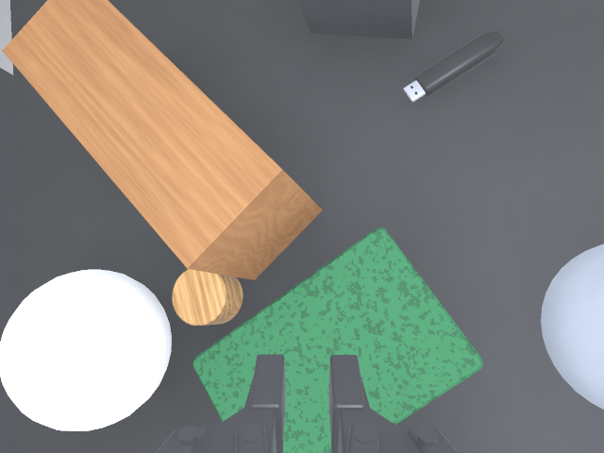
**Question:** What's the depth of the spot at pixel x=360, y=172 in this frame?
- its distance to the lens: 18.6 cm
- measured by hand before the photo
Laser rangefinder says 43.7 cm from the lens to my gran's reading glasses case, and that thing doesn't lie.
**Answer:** 18.6 cm

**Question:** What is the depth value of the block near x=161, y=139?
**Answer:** 14.4 cm

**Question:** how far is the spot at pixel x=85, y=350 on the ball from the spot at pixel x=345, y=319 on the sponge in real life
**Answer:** 8.5 cm

